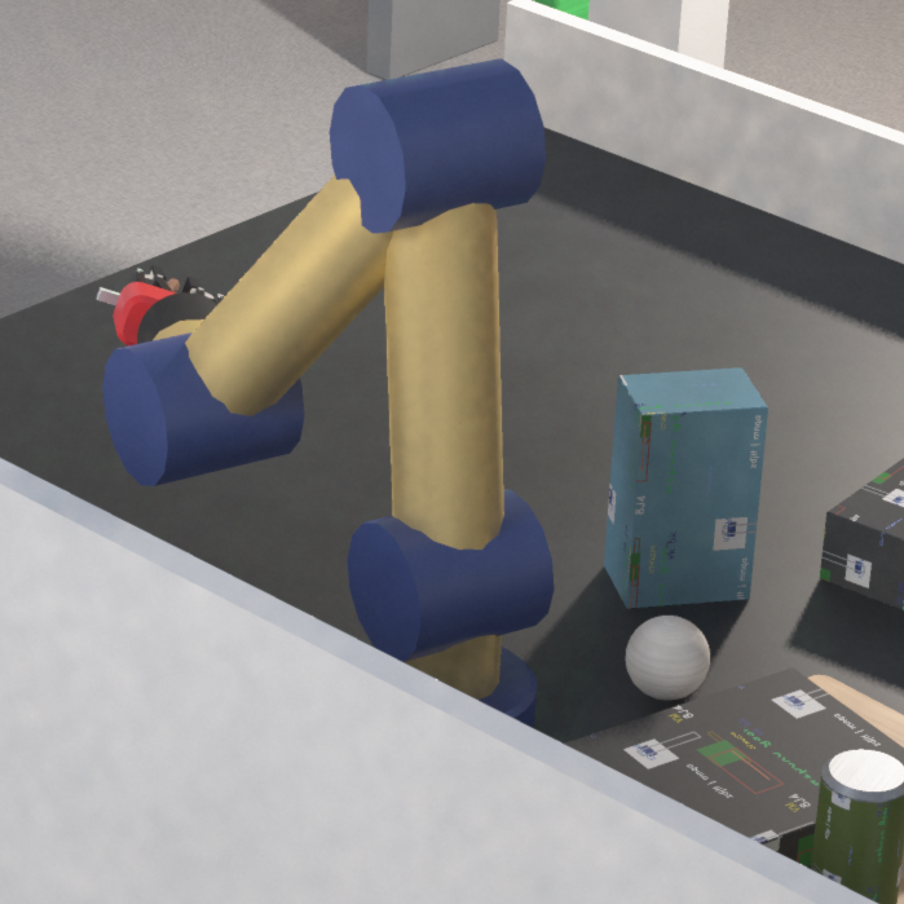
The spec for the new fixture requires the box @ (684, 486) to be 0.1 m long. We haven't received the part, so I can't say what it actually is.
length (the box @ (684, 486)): 0.16 m.
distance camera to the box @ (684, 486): 2.51 m.
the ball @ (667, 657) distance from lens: 2.41 m.
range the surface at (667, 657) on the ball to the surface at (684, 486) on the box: 0.15 m.
